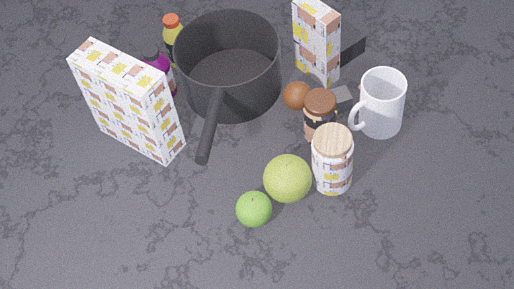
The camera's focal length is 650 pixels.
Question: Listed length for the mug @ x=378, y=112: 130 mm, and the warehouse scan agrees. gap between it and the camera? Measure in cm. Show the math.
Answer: Physical size = 13.0 cm (as stated)
Edge pixels: (369, 136), (393, 68)
Apparent size = √((393 - 369)² + (136 - 68)²) = 72 px
Distance = focal length · physical size / apparent size = 650 · 13.0 / 72 = 117.4 cm
